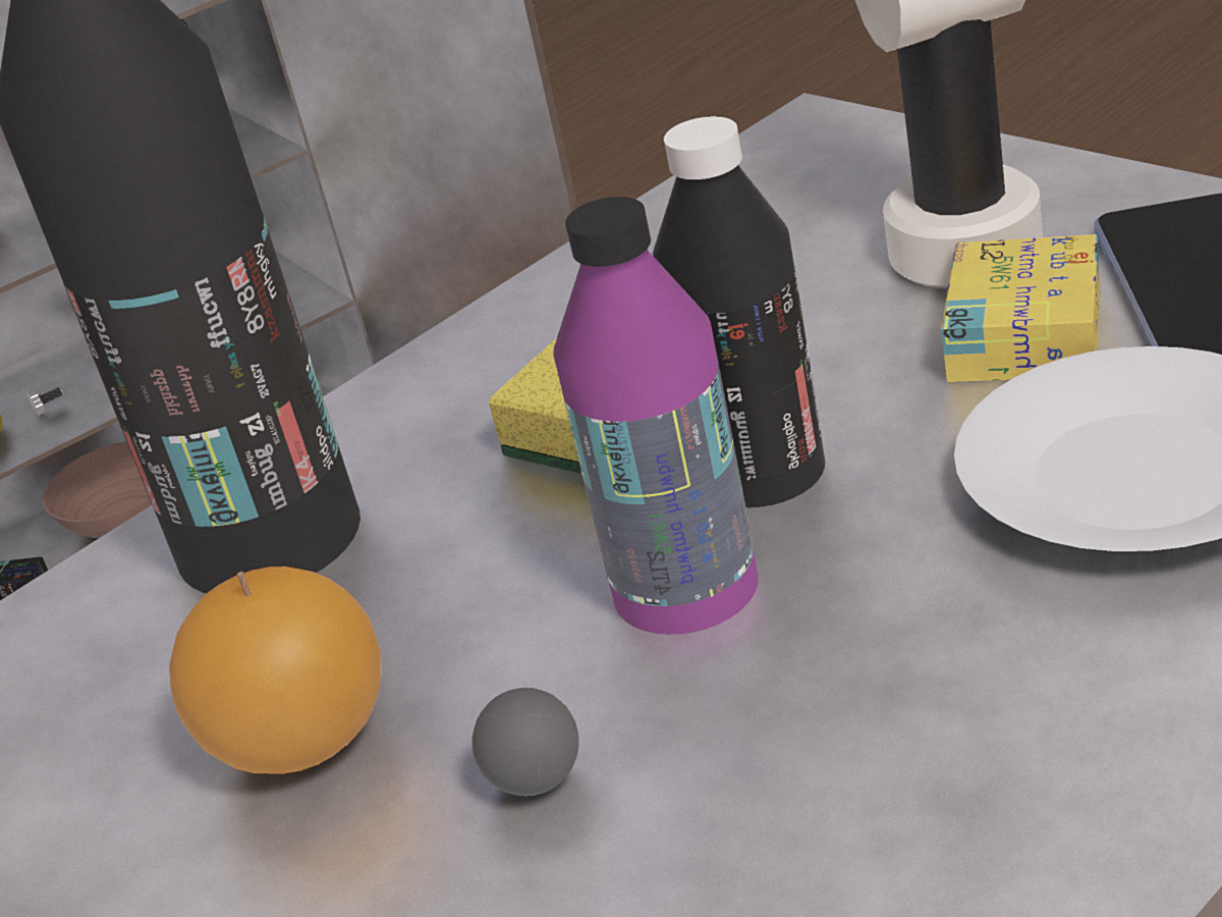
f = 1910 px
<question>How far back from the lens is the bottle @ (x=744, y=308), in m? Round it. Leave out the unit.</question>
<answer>0.79</answer>
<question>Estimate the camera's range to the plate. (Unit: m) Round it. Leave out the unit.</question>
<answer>0.82</answer>
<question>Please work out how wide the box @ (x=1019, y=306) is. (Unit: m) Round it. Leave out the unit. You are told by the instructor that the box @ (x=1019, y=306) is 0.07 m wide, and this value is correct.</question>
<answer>0.07</answer>
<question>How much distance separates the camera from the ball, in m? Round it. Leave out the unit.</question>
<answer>0.7</answer>
